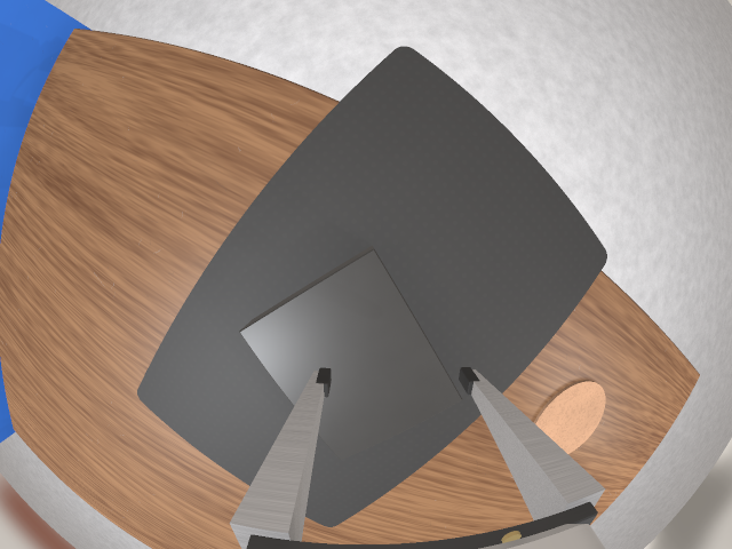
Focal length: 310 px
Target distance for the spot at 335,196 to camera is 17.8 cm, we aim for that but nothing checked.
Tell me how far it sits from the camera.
About 22 cm.

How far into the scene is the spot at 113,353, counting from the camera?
About 23.8 cm.

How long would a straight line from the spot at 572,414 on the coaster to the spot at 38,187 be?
About 66 cm.

